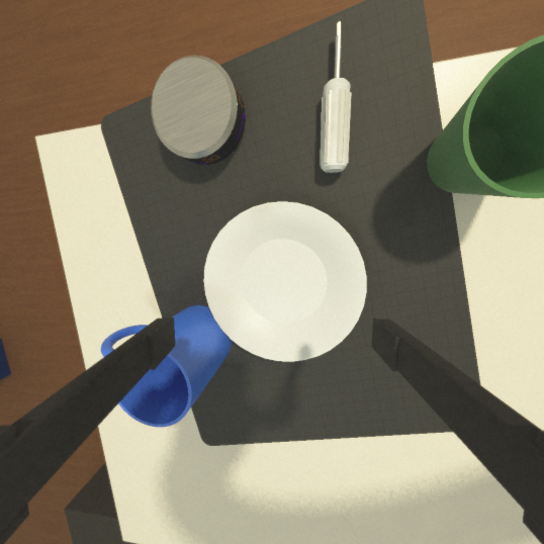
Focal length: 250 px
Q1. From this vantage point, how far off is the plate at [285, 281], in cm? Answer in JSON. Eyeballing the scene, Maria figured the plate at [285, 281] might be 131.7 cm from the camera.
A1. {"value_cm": 26.7}

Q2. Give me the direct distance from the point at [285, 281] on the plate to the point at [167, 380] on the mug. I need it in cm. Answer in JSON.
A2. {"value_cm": 16.6}

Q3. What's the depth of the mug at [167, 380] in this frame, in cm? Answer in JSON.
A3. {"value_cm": 26.6}

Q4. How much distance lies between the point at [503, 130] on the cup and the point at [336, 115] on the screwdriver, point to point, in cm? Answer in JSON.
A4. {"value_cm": 13.6}

